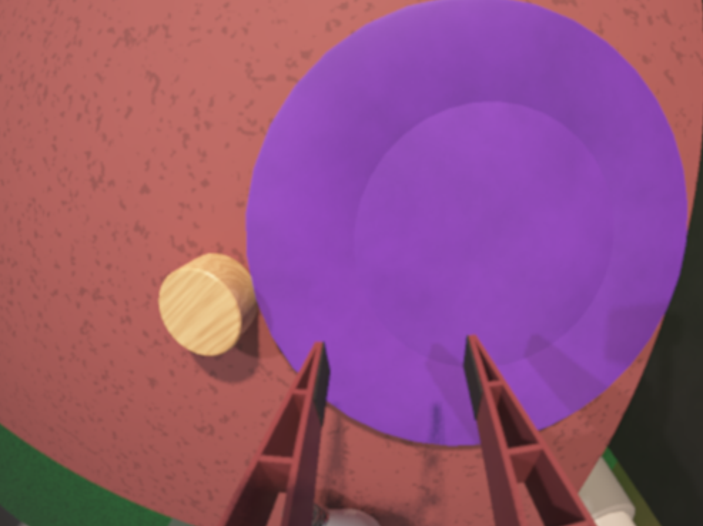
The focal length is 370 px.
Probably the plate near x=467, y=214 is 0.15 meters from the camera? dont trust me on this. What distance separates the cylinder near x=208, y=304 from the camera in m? ~0.184 meters
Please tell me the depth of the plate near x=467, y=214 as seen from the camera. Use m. ~0.186 meters
